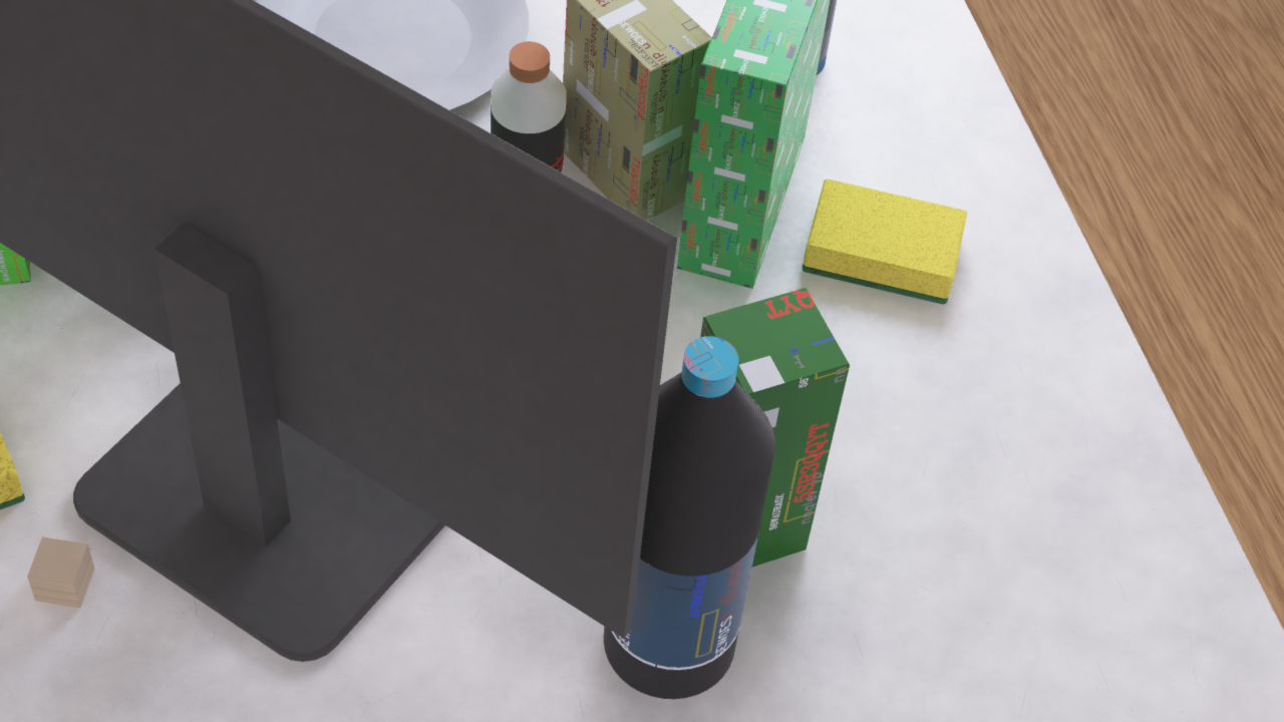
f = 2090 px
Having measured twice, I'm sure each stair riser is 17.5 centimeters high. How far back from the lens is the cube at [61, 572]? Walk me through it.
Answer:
True span ≈ 3.8 cm
Edges: (32, 567), (91, 577)
Span in the image = sqrt((91 - 32)^2 + (577 - 567)^2) = 60 px
Depth = focal length * true span / span in the image = 2090 * 3.8 / 60 = 132.4 cm
